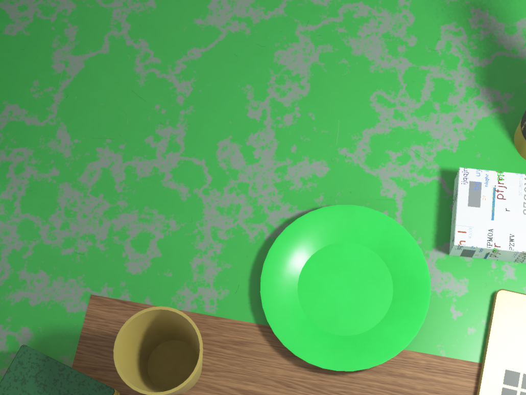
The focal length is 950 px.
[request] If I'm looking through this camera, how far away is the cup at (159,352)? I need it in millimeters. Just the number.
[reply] 1013
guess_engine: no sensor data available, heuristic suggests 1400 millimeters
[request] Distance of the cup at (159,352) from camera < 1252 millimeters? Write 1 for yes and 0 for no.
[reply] 1
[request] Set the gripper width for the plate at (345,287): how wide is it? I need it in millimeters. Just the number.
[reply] 182
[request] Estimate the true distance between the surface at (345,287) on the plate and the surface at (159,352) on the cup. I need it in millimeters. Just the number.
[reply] 210
